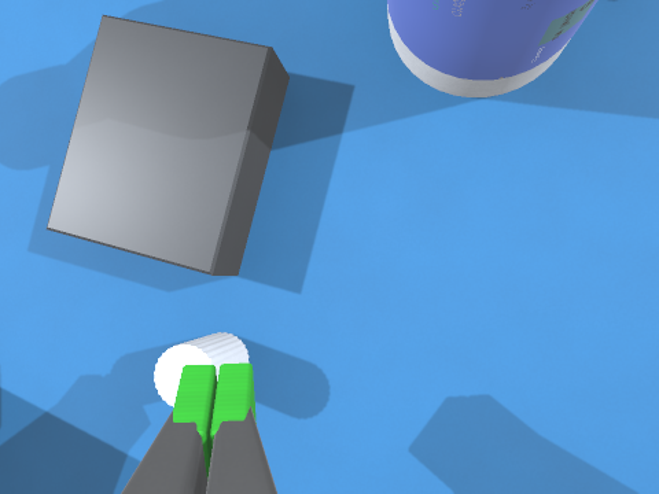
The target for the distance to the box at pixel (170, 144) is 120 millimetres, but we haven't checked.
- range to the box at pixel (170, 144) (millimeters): 152
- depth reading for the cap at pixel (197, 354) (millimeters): 142
